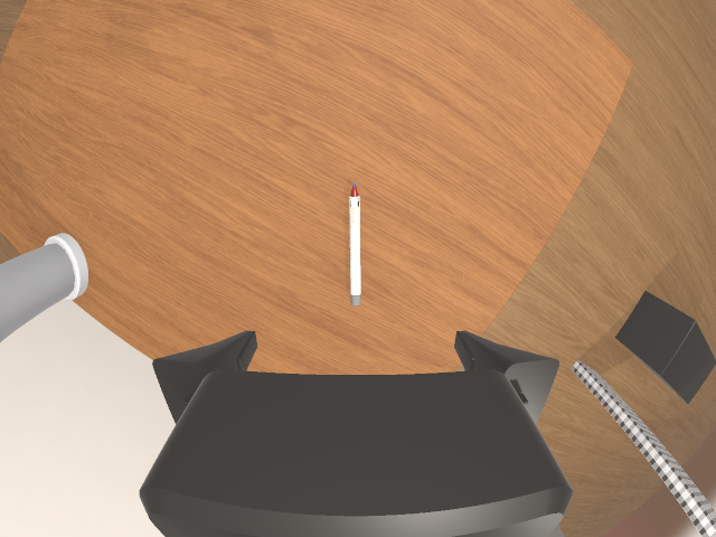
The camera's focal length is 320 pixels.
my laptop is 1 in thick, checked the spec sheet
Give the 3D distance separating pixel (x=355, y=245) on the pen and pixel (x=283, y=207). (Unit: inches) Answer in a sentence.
Pixel (x=355, y=245) on the pen and pixel (x=283, y=207) are 3 in apart.
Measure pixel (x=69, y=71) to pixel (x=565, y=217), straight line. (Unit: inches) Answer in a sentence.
As the crow flies, pixel (x=69, y=71) to pixel (x=565, y=217) is 54.7 in.
